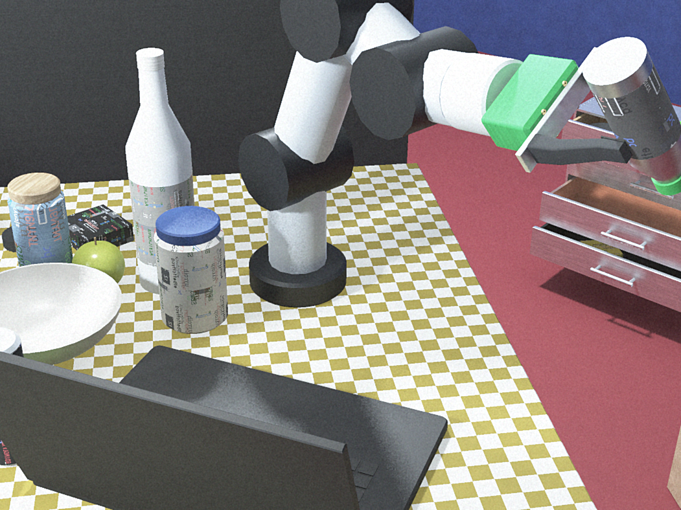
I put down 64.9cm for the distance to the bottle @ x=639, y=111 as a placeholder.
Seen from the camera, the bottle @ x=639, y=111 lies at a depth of 79.9cm.
